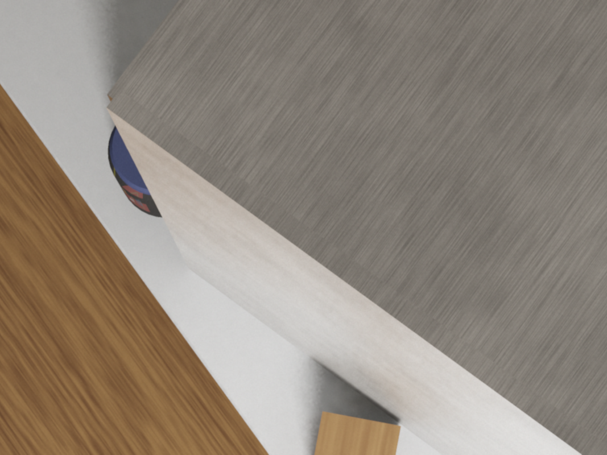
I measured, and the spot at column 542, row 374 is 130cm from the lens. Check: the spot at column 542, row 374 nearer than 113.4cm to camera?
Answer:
No.
